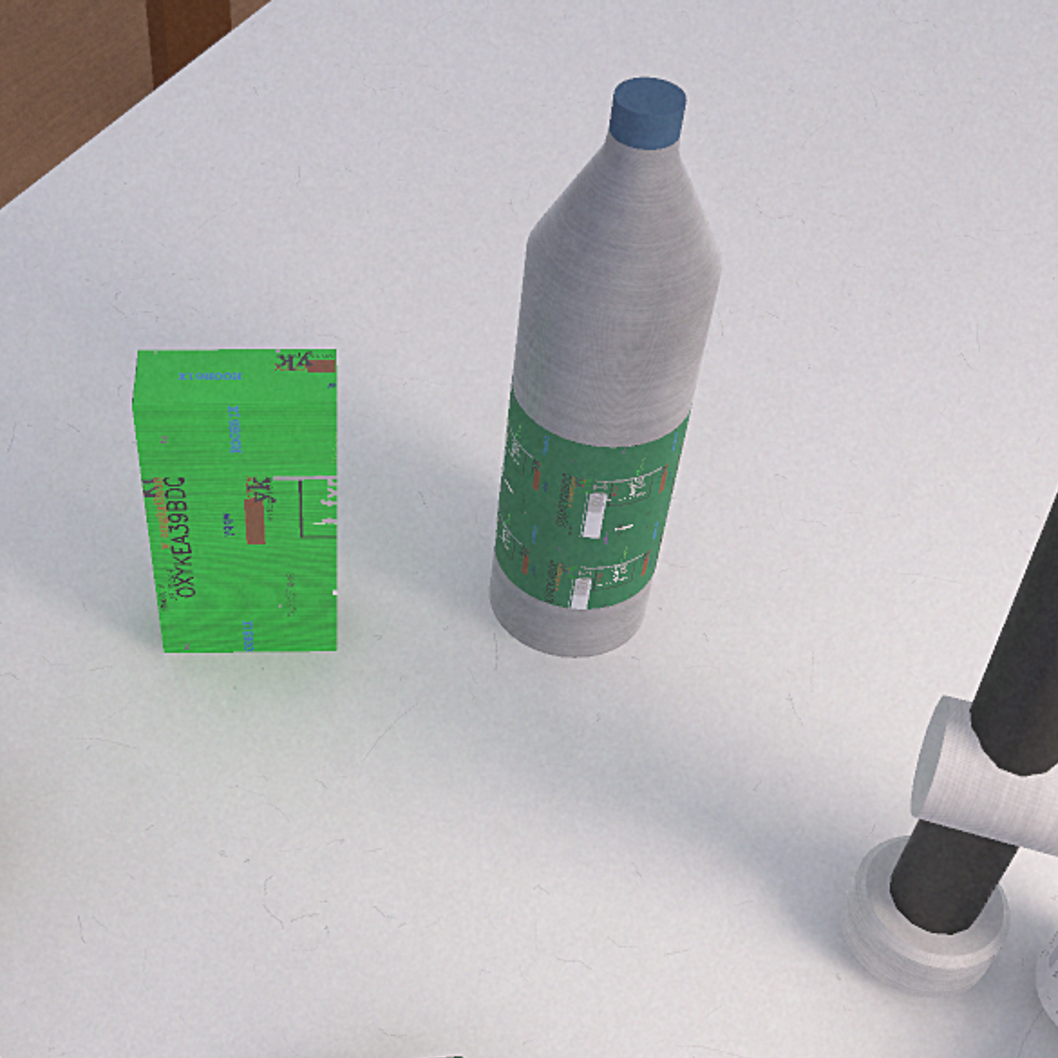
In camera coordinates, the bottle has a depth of 27.5 inches.
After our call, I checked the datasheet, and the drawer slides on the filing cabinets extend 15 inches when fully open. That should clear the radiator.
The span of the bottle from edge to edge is 3.3 inches.
